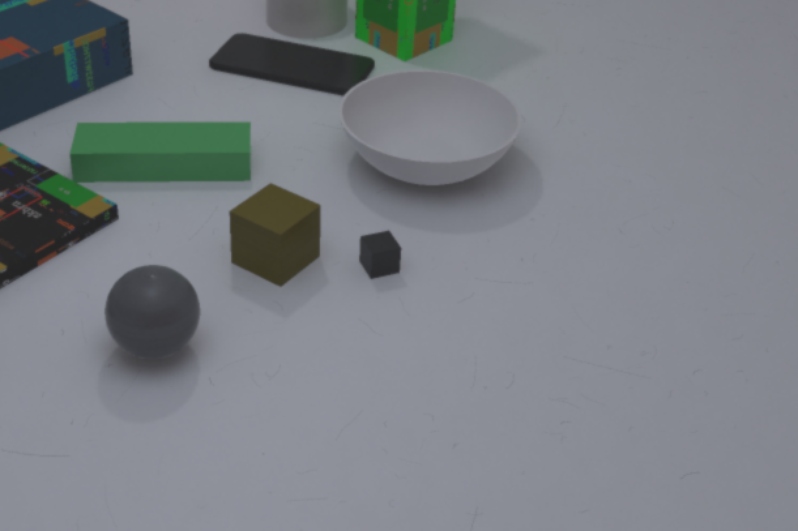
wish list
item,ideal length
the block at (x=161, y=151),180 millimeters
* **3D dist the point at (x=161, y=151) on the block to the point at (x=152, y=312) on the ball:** 247 millimeters.
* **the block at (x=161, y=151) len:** 153 millimeters.
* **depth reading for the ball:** 811 millimeters.
